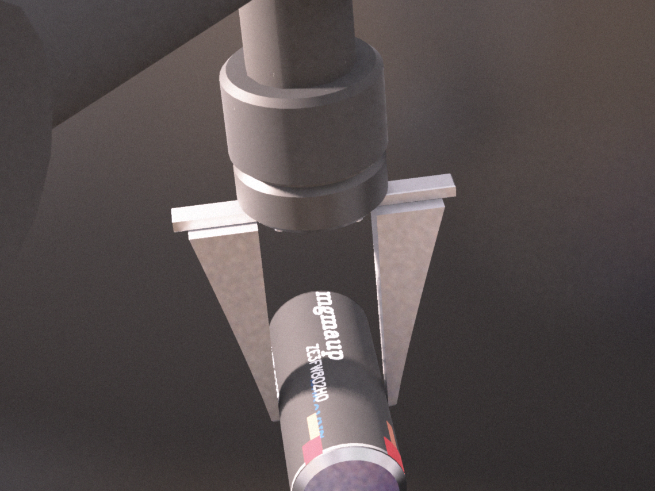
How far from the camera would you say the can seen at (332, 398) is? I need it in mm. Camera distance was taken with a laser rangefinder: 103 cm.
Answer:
1030
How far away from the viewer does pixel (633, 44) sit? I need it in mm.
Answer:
1224
